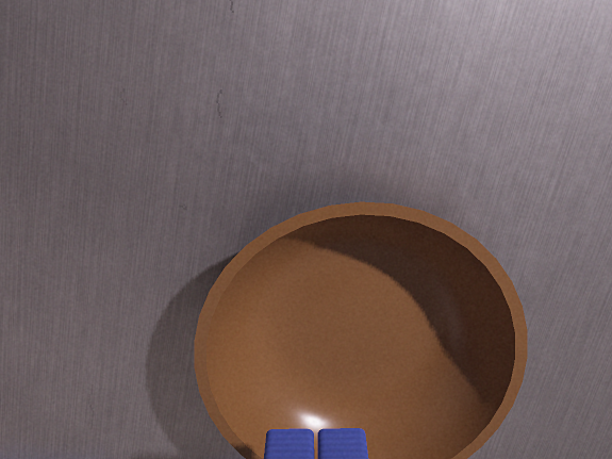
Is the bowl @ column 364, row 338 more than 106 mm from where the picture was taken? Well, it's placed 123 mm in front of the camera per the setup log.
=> Yes.
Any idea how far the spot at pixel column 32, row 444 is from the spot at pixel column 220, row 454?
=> 45 mm
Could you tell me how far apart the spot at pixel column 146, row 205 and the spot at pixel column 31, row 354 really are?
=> It comes to 45 mm.
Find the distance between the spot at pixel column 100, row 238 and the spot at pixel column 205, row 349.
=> I get 34 mm.
